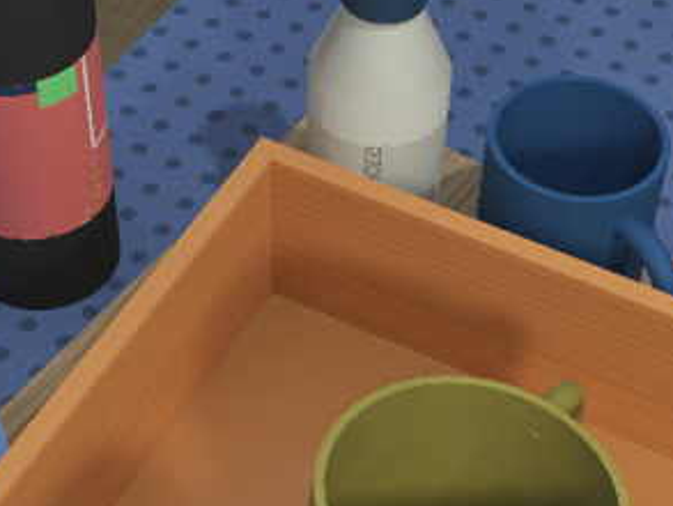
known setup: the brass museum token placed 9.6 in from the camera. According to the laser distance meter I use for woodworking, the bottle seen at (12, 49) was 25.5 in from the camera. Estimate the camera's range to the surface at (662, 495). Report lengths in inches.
That's 27.3 in.
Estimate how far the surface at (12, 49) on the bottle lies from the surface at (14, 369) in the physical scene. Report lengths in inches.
I get 6 in.
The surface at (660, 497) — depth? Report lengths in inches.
27.2 in from the camera.
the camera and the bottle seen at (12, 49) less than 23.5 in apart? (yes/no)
No
